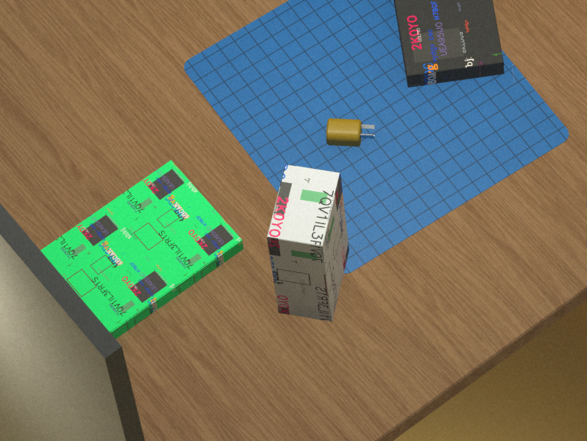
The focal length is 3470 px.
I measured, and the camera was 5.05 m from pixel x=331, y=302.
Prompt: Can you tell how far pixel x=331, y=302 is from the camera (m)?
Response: 5.05 m

